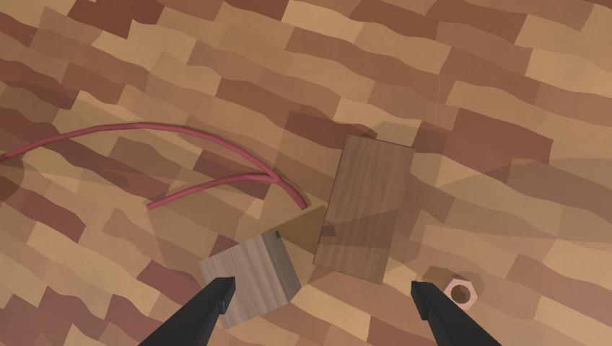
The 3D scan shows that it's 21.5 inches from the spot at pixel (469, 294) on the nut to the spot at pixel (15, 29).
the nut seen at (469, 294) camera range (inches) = 10.6
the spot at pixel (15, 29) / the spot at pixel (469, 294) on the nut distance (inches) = 21.5
